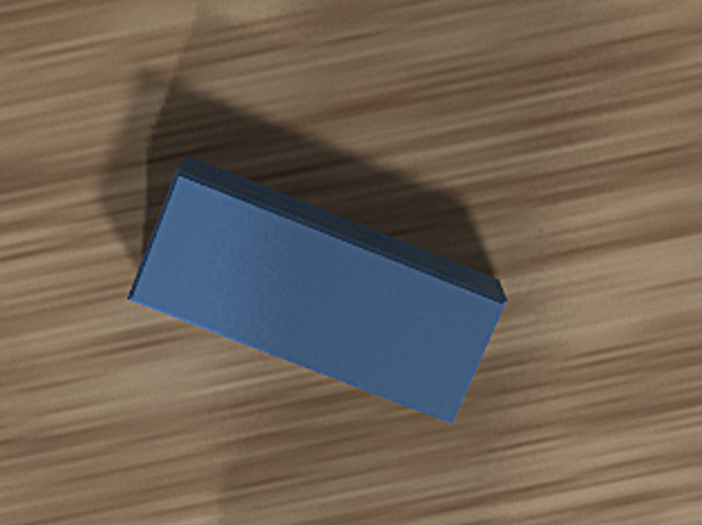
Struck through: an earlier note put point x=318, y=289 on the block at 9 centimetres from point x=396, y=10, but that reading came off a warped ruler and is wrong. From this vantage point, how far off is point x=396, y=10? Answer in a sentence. The camera is 44.8 centimetres from point x=396, y=10.
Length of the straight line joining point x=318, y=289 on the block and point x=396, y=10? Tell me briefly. Looks like 9.1 centimetres.
